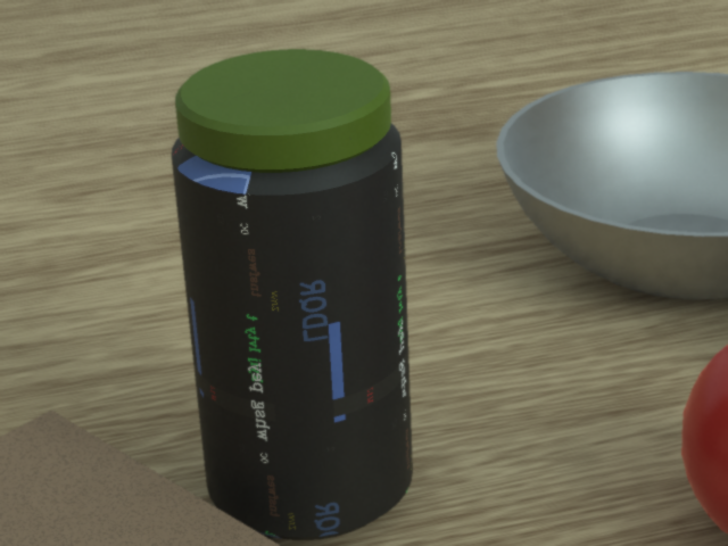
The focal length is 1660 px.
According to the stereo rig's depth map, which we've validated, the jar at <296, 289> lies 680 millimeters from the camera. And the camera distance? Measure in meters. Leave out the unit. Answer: 0.68
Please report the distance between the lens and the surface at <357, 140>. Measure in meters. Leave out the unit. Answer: 0.666
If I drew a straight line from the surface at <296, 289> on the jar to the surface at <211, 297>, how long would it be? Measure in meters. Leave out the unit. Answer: 0.041
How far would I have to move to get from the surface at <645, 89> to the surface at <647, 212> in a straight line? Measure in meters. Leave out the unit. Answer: 0.08
